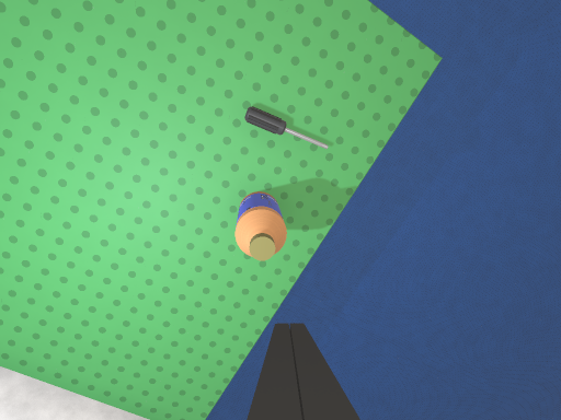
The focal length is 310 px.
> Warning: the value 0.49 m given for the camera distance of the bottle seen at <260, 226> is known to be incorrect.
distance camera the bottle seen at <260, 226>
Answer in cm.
It's roughly 37.4 centimetres from the lens.
